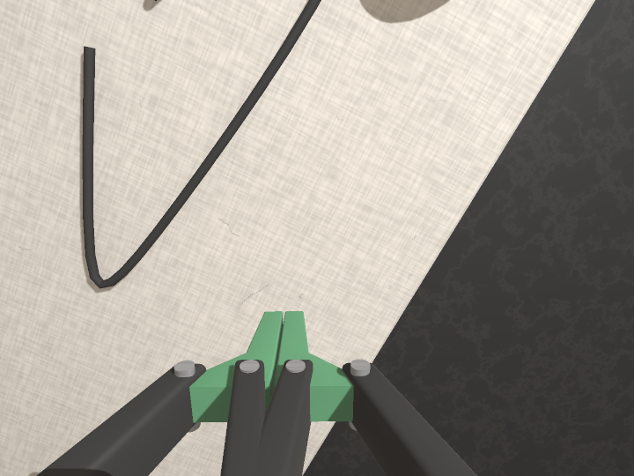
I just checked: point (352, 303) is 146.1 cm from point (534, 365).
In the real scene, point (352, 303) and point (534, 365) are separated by 146.1 cm, point to point.
